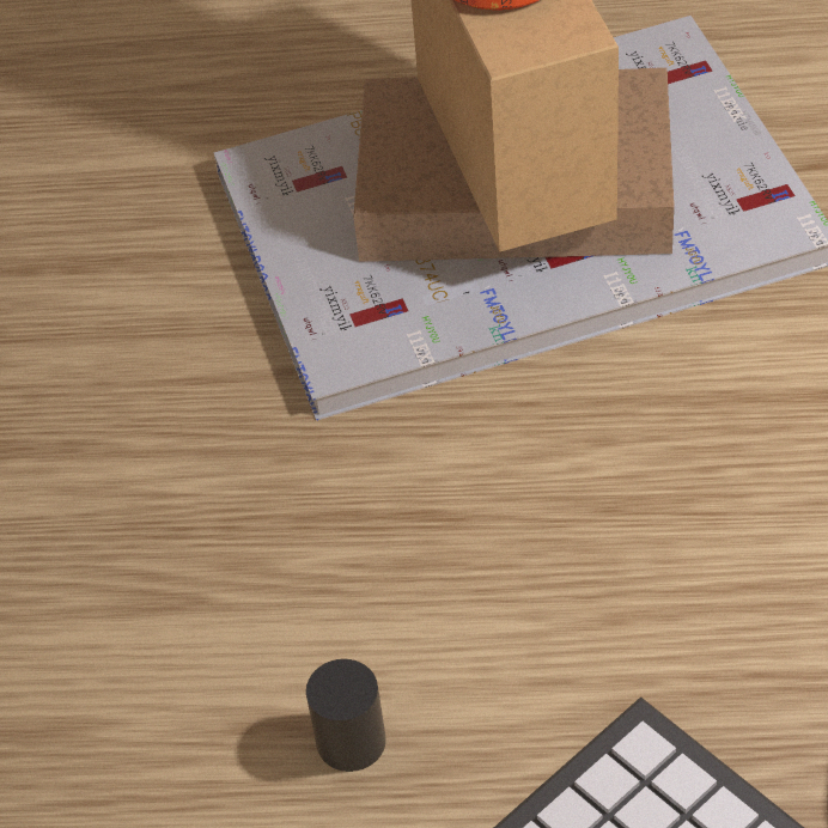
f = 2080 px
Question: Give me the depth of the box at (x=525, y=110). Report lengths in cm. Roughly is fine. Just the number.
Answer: 81

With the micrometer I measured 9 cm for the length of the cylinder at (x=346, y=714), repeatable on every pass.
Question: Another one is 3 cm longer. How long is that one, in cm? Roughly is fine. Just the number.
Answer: 12

